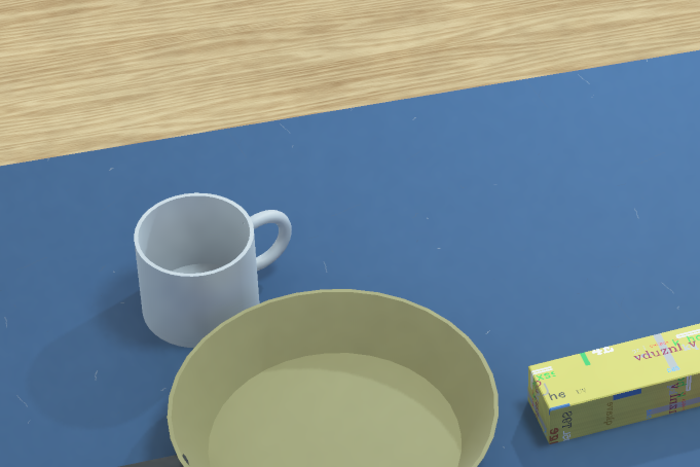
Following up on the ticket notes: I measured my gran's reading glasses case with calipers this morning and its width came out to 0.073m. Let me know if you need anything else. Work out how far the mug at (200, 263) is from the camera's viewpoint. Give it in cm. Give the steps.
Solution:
Real span ≈ 9.6 cm
Edge pixels: (136, 254), (257, 285)
Span in pixels = √((257 − 136)² + (285 − 254)²) = 125 px
Focal length ≈ 3070 px
Distance from the camera = focal length × real span / span in pixels = 3070 × 9.6 / 125 = 235.8 cm
